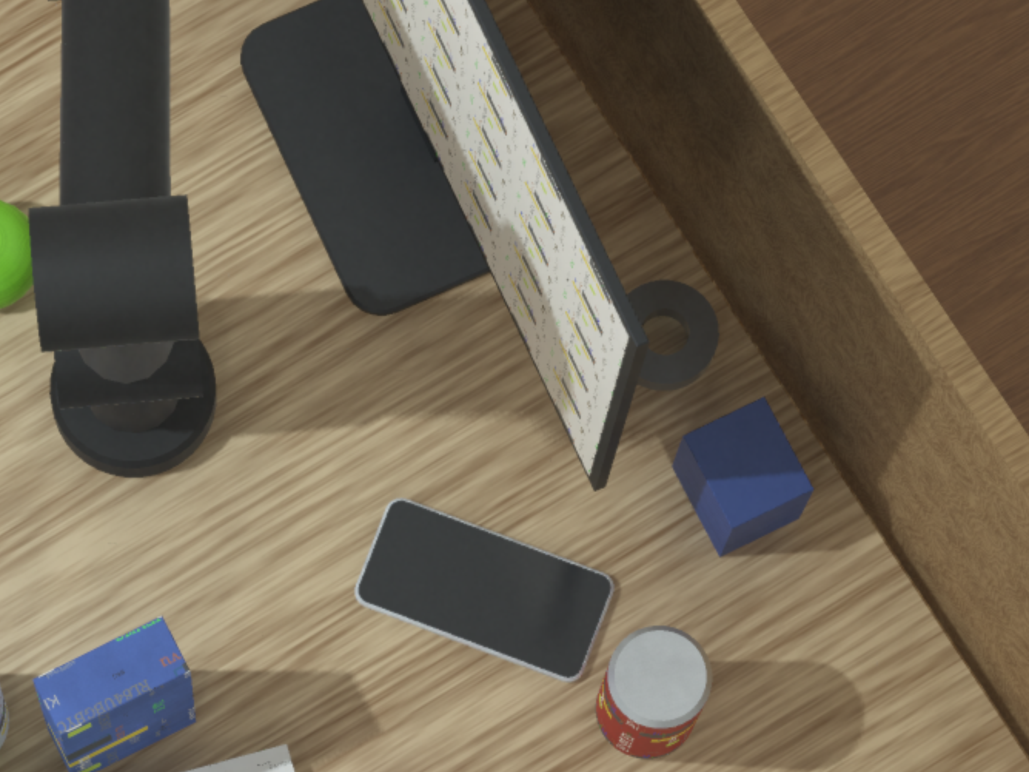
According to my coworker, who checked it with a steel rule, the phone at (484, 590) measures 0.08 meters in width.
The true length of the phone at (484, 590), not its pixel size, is 0.17 meters.
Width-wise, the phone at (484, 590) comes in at 0.08 meters.
